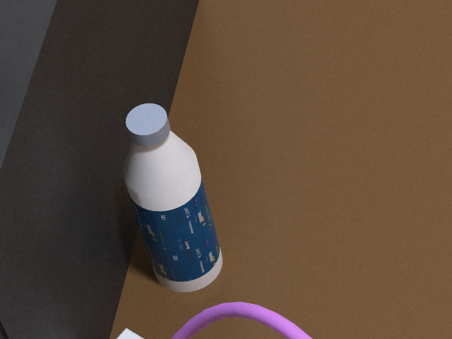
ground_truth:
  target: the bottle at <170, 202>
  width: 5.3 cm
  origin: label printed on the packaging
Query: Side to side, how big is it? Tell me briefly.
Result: In reality, the bottle at <170, 202> is 5.3 cm wide.
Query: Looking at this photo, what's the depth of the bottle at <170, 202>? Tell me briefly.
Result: In camera coordinates, the bottle at <170, 202> has a depth of 114.4 cm.
